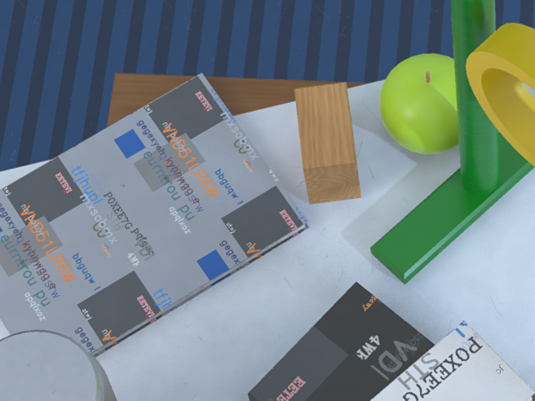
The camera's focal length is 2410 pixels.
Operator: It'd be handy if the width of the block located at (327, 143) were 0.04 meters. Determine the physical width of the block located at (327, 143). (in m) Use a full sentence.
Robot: Width-wise, the block located at (327, 143) comes in at 0.03 meters.
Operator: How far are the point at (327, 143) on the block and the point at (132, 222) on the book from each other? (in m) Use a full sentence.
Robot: Between the point at (327, 143) on the block and the point at (132, 222) on the book, the distance is 0.13 meters.
